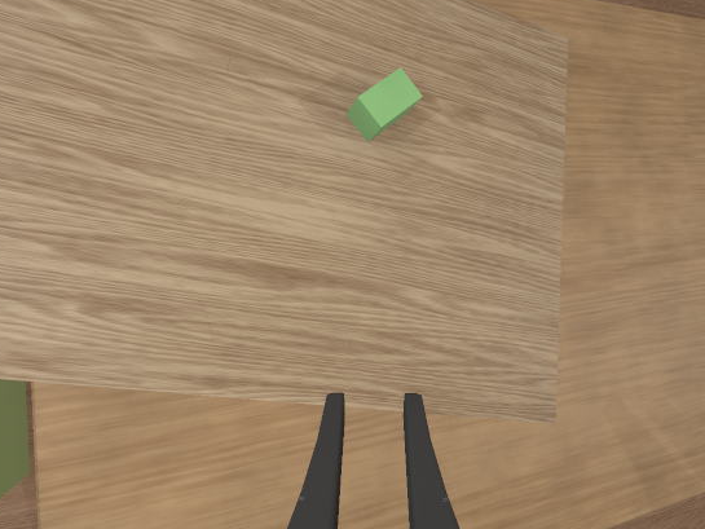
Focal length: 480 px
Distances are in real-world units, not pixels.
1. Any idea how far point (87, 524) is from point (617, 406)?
Roughly 45.9 centimetres.
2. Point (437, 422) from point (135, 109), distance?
Around 34.1 centimetres, point to point.
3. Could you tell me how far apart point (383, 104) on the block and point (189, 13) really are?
Just about 16.8 centimetres.
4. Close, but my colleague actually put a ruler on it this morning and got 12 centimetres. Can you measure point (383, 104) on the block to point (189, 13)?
12 centimetres
